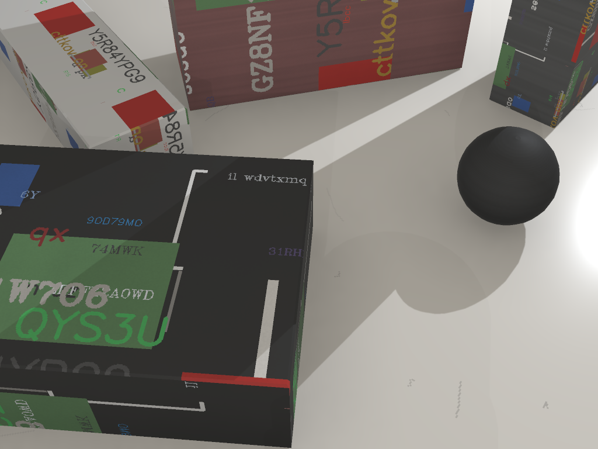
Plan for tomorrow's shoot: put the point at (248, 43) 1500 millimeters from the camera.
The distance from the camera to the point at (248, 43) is 354 millimeters.
